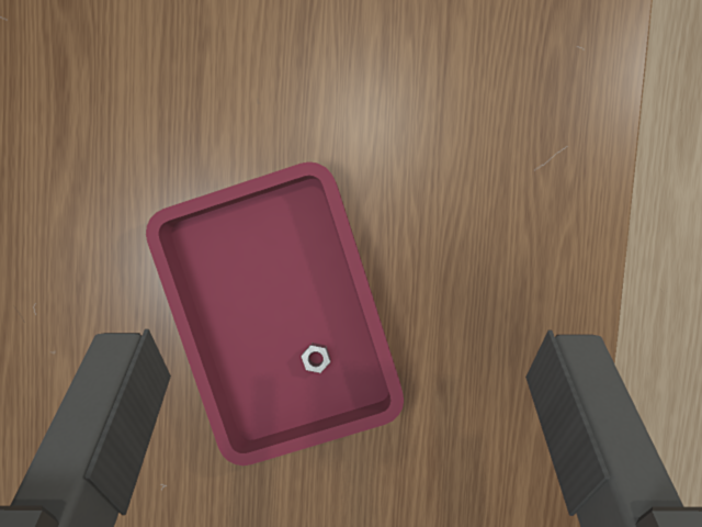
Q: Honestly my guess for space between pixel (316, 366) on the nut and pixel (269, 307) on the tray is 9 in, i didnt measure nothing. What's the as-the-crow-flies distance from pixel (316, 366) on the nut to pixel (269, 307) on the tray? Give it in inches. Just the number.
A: 1.9
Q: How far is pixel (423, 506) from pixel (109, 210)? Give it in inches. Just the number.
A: 11.3
